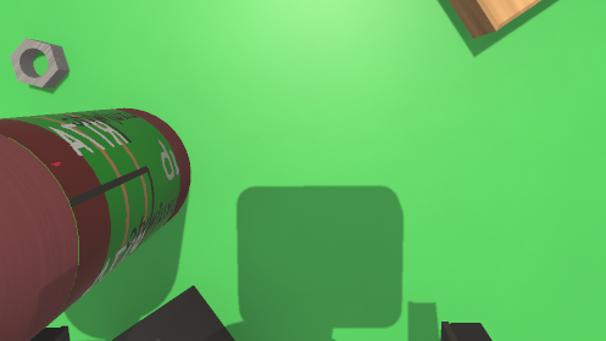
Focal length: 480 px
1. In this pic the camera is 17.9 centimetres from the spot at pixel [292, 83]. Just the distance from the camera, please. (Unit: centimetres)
17.9
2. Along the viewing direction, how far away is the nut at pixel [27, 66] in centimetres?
17.8
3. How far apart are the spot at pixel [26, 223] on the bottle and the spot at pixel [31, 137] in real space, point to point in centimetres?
2.7
